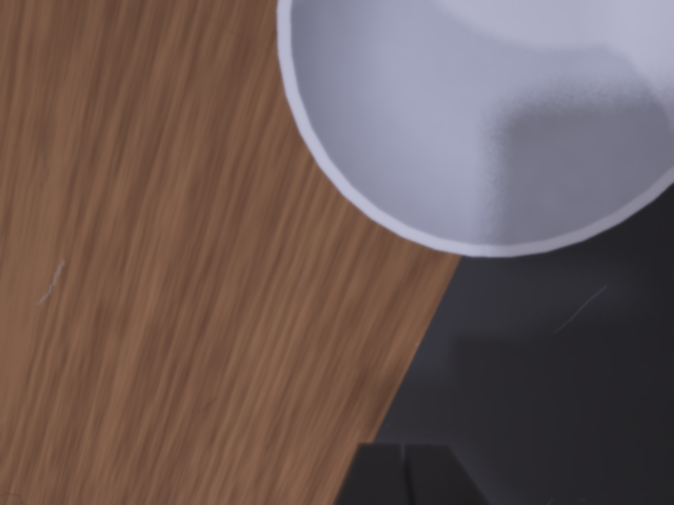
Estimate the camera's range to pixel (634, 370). 167 mm
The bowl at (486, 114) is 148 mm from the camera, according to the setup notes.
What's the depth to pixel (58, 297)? 179 mm
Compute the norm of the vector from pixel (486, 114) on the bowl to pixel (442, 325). 69 mm
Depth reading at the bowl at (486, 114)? 148 mm
